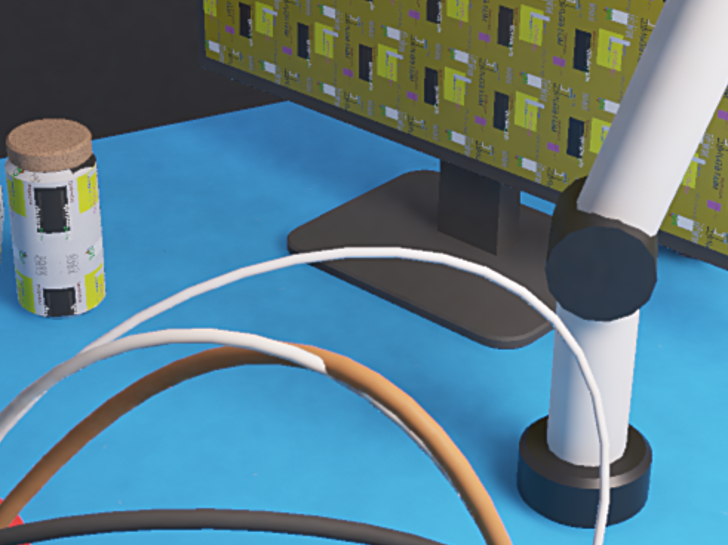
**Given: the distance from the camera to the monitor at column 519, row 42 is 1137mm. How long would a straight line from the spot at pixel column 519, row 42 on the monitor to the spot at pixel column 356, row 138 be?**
about 316mm

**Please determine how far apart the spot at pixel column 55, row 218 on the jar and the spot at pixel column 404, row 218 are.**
about 282mm

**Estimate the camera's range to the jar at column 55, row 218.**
about 1130mm

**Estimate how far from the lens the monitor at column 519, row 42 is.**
1137mm

